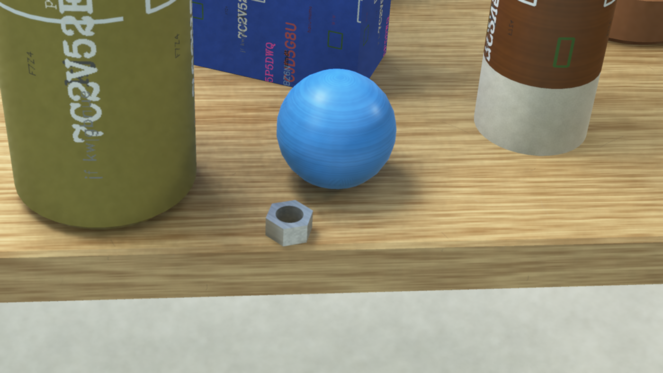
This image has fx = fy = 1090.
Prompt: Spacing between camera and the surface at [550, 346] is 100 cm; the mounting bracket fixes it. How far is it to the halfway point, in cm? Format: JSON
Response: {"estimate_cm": 50}

